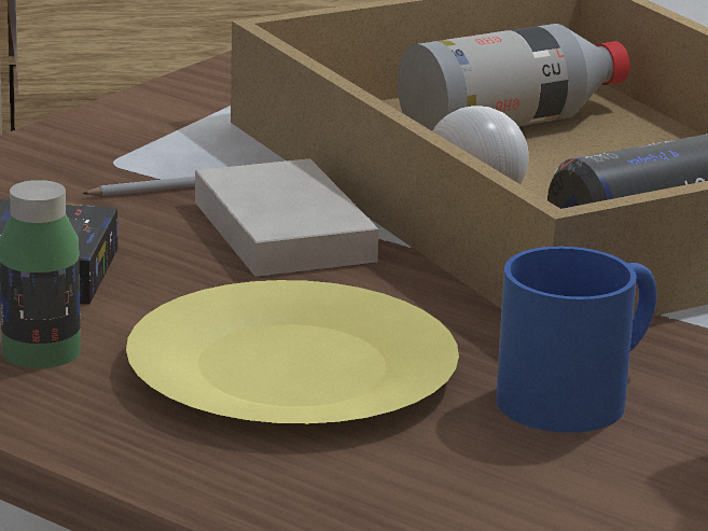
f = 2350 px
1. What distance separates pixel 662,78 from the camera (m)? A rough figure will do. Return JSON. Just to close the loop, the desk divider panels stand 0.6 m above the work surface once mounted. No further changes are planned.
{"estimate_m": 1.7}
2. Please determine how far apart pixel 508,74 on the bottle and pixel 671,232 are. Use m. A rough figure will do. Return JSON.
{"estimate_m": 0.3}
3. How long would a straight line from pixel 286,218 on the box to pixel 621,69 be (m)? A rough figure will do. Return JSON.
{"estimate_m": 0.4}
